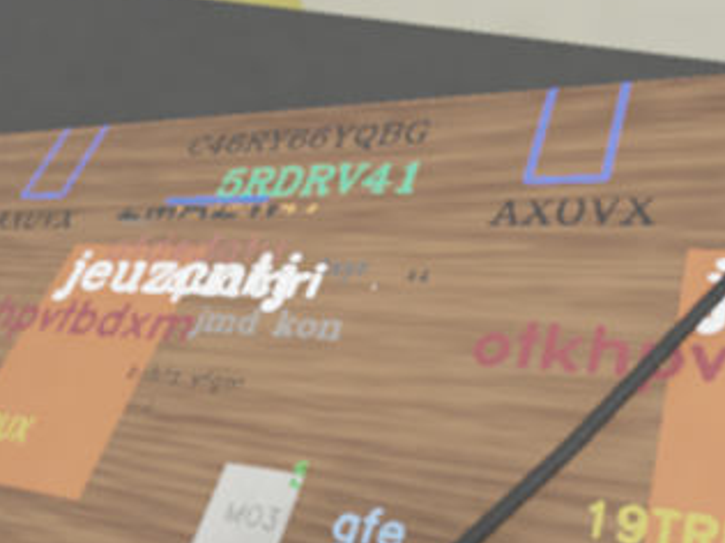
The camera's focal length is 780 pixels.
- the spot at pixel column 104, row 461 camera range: 21.7 centimetres.
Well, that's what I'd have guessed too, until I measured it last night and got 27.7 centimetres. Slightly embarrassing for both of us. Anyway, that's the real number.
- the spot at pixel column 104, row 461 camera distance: 27.7 centimetres.
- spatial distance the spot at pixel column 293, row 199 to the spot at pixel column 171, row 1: 23 centimetres.
